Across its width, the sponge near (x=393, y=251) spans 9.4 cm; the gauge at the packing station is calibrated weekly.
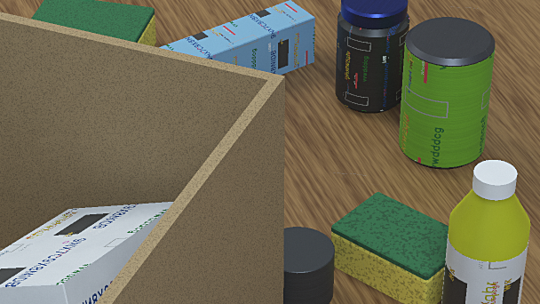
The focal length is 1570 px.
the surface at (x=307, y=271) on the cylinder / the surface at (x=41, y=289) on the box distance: 26.1 cm
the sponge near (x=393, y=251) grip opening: 9.4 cm
